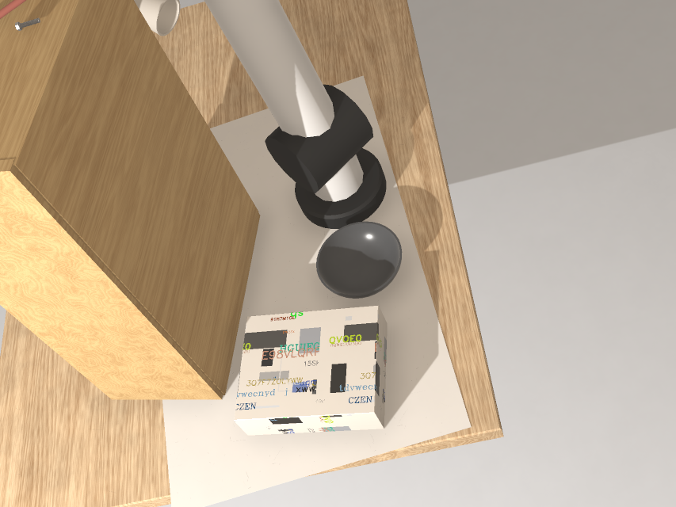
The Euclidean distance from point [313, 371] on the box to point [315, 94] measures 37cm.
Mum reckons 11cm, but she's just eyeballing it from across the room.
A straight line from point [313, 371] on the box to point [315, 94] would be 37cm long.
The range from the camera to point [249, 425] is 118cm.
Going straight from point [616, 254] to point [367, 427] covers 102cm.
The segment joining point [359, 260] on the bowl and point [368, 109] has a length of 30cm.
